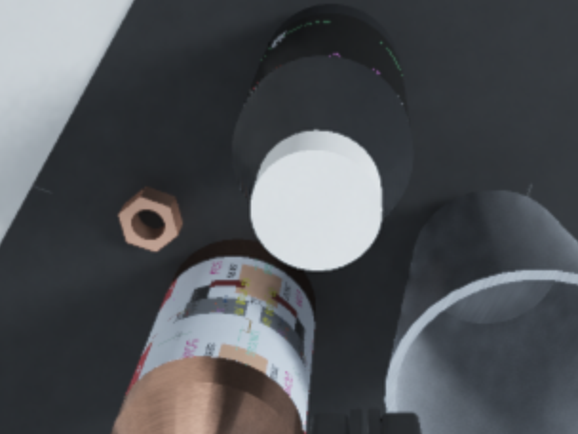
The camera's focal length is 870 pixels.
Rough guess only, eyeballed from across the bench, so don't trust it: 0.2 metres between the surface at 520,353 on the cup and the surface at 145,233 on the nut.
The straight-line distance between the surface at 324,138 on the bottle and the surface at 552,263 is 0.082 metres.
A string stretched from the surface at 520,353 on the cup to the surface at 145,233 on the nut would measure 0.147 metres.
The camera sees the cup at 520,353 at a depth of 0.316 metres.
